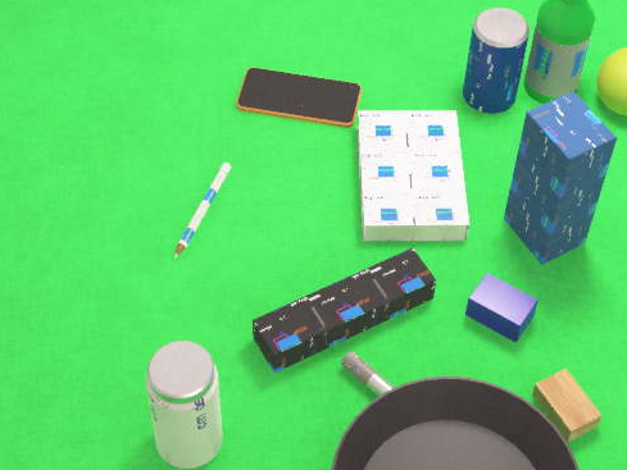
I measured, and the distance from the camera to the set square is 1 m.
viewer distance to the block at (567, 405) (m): 1.32
